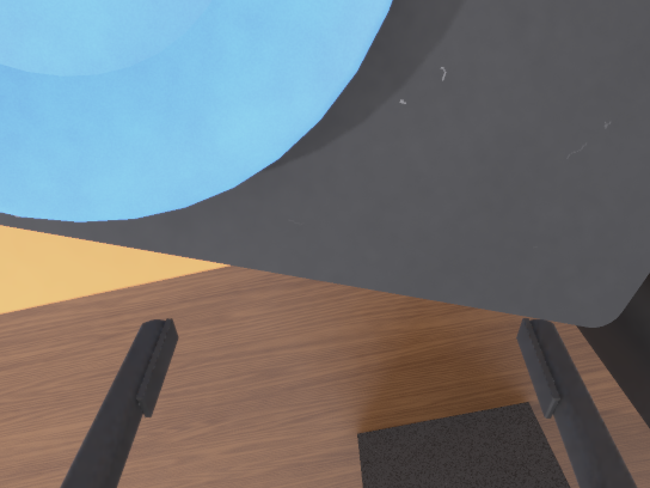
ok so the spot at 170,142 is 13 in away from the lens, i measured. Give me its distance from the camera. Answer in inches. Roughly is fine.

13

